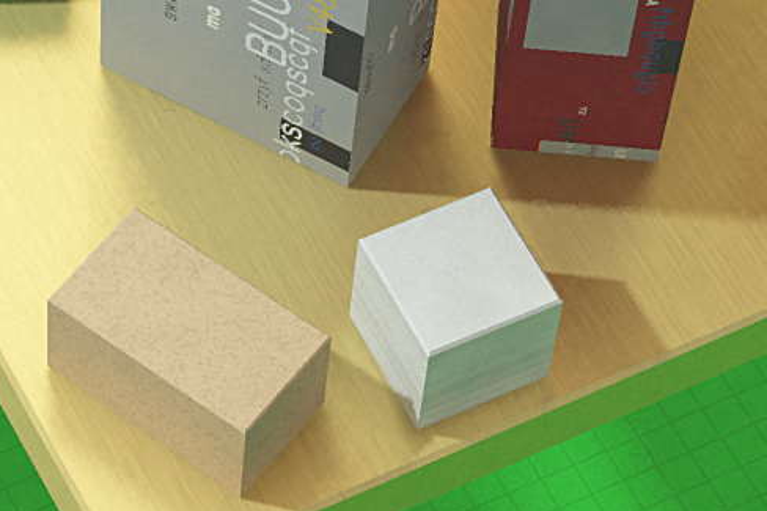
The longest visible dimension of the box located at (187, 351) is 0.09 m.
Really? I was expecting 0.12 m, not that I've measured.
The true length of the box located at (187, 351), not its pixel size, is 0.09 m.
